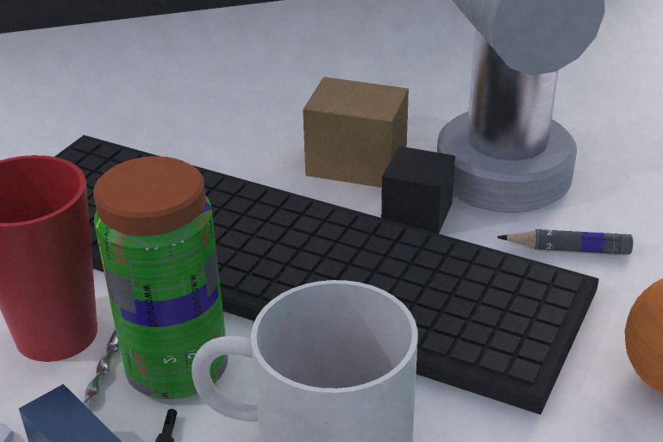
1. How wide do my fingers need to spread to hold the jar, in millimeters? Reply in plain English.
About 62 mm.
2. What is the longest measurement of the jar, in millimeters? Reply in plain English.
Probably 145 mm.
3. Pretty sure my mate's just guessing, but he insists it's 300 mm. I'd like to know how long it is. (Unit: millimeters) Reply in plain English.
Looks like 145 mm.
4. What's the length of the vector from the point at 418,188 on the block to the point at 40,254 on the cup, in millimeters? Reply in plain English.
About 271 mm apart.
